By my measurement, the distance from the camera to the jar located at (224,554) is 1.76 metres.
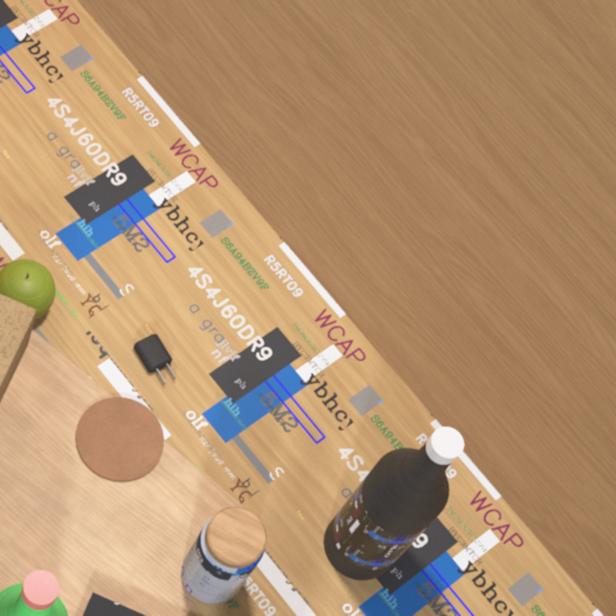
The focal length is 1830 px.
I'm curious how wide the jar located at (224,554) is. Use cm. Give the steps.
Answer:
Depth ≈ 176.0 cm (as stated)
Endpoints: (197, 538), (252, 571)
Size in the image = sqrt((252 - 197)^2 + (571 - 538)^2) = 64 px
True size = depth * size in the image / focal length = 176.0 * 64 / 1830 = 6.2 cm
